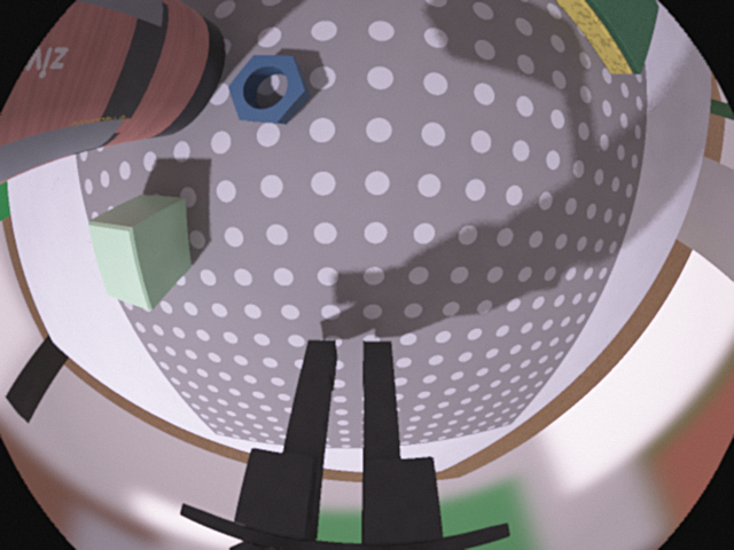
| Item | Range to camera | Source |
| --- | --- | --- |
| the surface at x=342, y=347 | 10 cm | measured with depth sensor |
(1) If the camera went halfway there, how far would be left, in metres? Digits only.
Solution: 0.05
